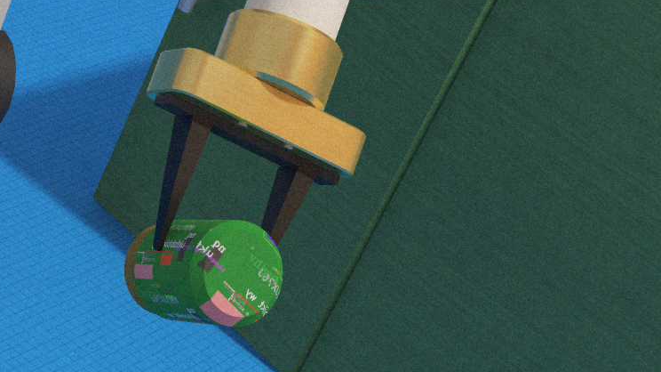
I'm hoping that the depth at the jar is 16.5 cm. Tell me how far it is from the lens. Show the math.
Physical span ≈ 6.0 cm
Opposite edges: (203, 220), (203, 323)
Span in pixels = 323 - 220 = 103 px
Focal length ≈ 2070 px
Distance from the camera = focal length · physical span / span in pixels = 2070 · 6.0 / 103 = 120.6 cm
